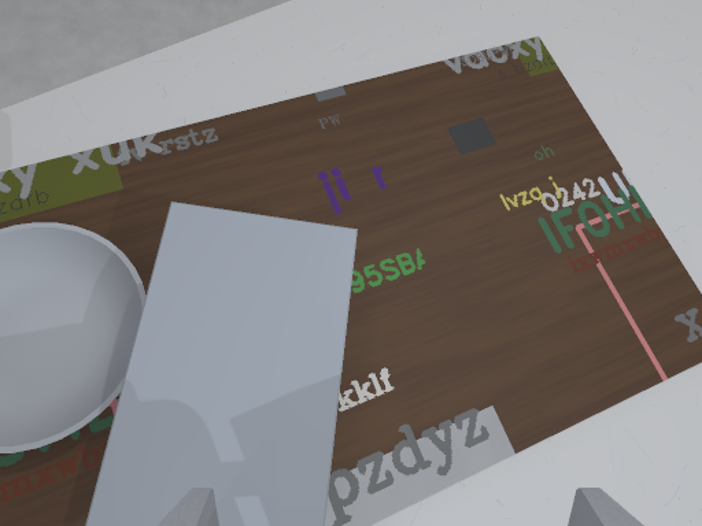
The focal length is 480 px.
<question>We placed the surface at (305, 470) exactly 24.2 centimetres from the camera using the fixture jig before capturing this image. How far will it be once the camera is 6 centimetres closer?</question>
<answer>18.2 centimetres.</answer>
